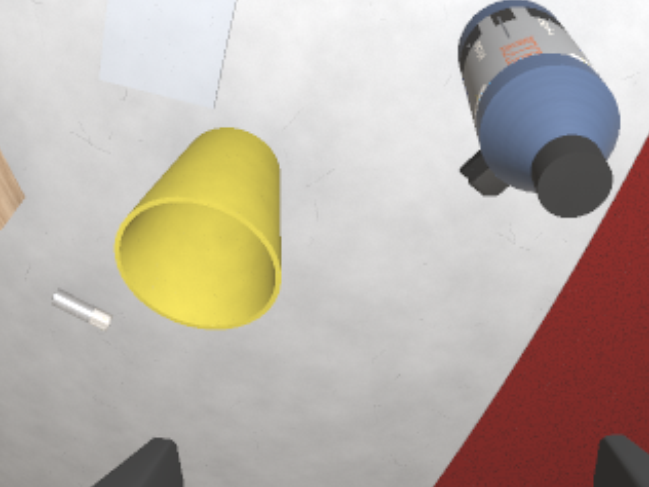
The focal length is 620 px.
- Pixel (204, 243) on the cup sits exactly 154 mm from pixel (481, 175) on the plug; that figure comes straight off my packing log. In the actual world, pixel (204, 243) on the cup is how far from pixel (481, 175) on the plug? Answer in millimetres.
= 154
